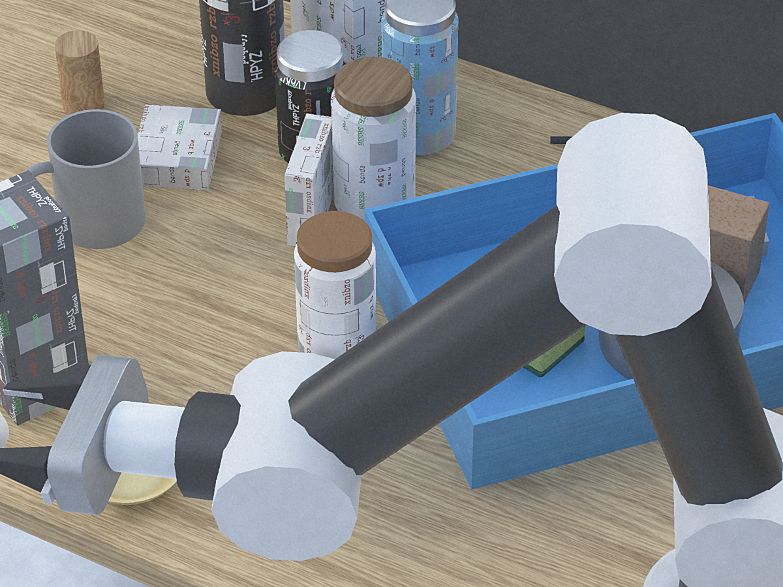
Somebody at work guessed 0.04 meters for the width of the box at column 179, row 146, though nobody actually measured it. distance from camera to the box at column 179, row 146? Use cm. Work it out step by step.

True size: about 7.1 cm
Endpoints: (138, 145), (217, 149)
Size in pixels = sqrt((217 - 138)^2 + (149 - 145)^2) = 79 px
Focal length: about 2370 px
Depth = focal length * true size / size in pixels = 2370 * 7.1 / 79 = 213.0 cm
